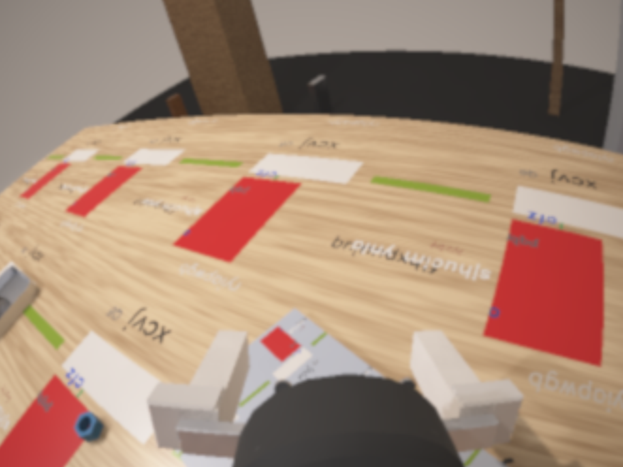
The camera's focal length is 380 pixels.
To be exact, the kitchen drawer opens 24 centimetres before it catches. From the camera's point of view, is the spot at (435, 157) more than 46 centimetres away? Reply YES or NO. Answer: NO
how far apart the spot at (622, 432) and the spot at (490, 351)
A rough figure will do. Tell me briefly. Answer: ~10 centimetres
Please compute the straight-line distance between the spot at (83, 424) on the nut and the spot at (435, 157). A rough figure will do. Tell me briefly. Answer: Around 41 centimetres, point to point.
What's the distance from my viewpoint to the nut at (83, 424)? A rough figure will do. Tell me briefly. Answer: About 22 centimetres from the camera.
